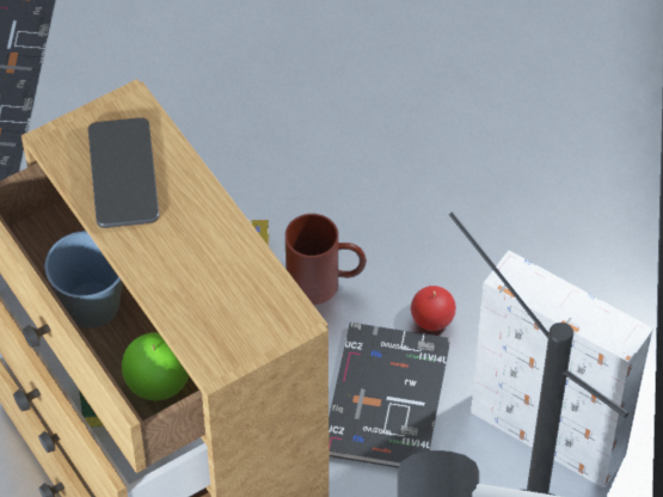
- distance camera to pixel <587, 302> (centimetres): 279
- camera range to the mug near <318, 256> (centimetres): 306
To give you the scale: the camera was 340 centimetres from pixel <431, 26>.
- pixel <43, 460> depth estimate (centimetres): 295
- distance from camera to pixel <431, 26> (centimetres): 340
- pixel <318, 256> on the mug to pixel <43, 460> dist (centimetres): 44
